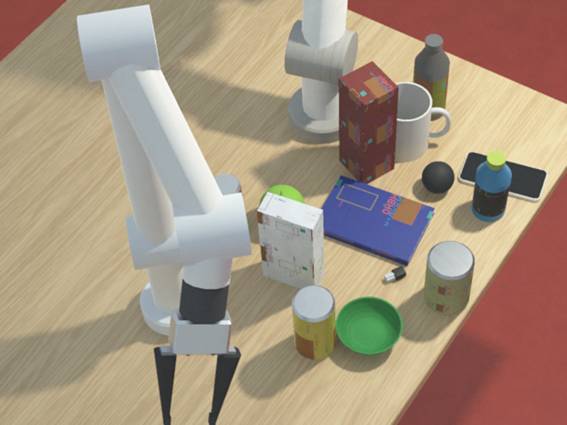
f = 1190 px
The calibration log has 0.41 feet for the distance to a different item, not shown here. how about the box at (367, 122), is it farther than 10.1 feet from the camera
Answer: No
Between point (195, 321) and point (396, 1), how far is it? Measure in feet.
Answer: 7.5 feet
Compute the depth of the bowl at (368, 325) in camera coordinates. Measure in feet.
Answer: 6.2 feet
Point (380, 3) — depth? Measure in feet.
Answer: 11.9 feet
